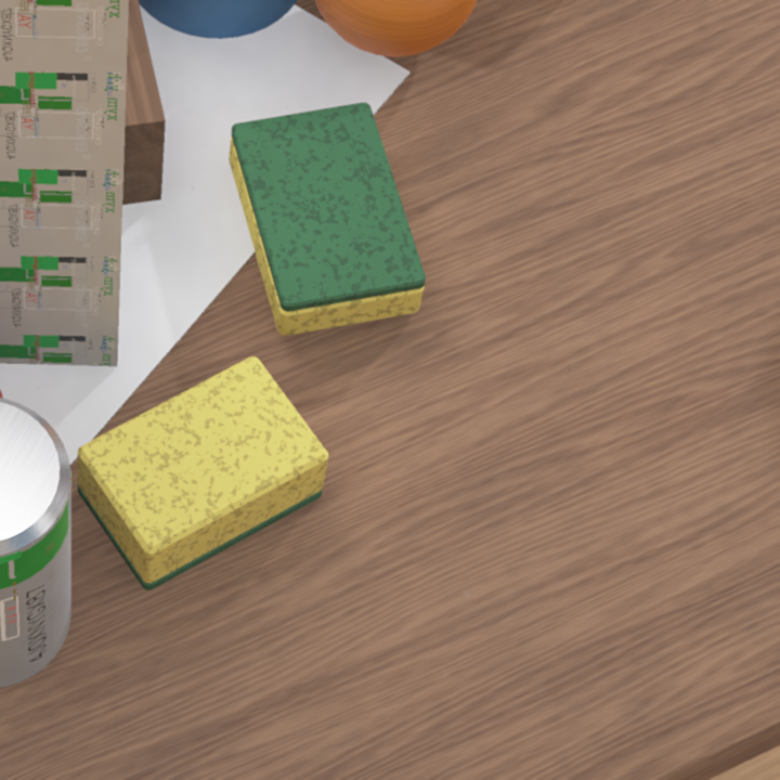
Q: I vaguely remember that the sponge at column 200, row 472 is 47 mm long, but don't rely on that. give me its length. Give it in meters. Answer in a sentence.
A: Along its longest axis, the sponge at column 200, row 472 measures 0.09 m.
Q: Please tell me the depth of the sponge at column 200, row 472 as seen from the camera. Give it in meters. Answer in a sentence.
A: Measured from the camera, the sponge at column 200, row 472 is 1.028 m away.
